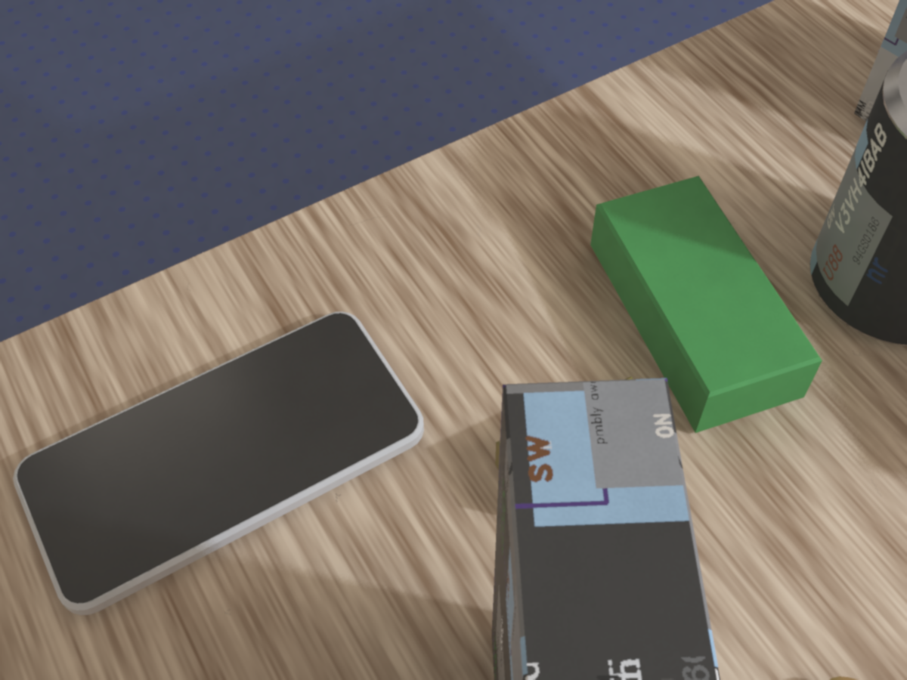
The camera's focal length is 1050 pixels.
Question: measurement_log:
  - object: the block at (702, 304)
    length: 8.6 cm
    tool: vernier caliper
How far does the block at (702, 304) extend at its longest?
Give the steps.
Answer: True size ≈ 8.6 cm (given)
No estimate is needed, so the answer is 8.6 cm.
